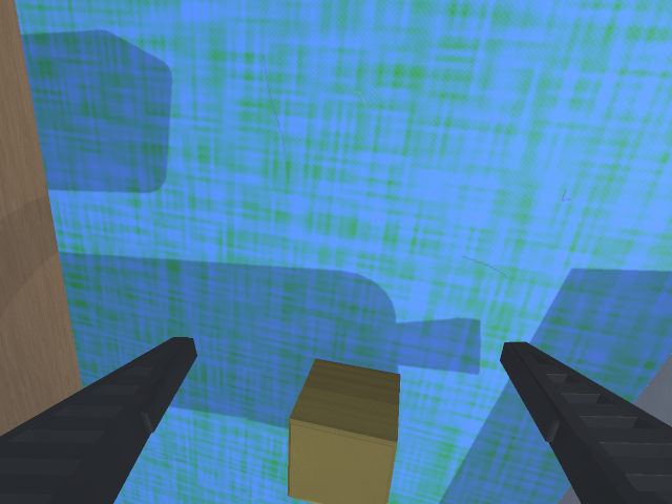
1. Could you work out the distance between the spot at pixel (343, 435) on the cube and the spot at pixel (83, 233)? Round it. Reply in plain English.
The direct distance between the spot at pixel (343, 435) on the cube and the spot at pixel (83, 233) works out to 13 centimetres.
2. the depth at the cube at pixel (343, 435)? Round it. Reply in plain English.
The cube at pixel (343, 435) has a depth from the camera of 10 centimetres.
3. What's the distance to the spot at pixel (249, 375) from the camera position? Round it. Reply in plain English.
The distance between the lens and the spot at pixel (249, 375) is 14 centimetres.
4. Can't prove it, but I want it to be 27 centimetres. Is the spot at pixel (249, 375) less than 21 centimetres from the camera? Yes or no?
yes
